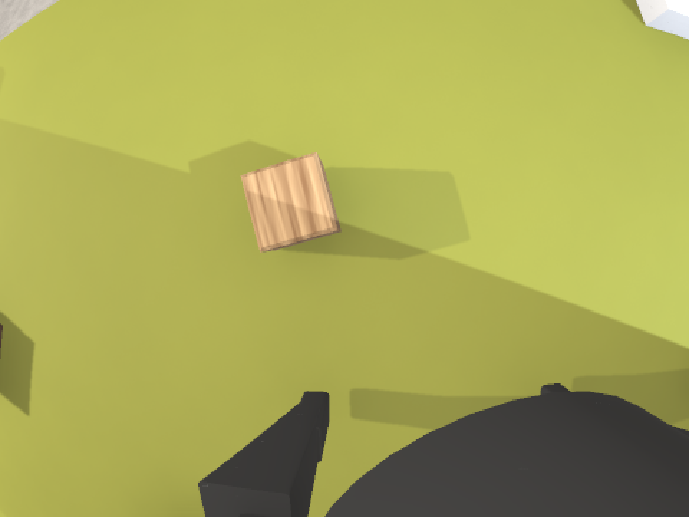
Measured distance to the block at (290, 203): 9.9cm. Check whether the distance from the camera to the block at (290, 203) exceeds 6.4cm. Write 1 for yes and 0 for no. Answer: 1
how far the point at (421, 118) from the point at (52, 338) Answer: Approx. 18cm.
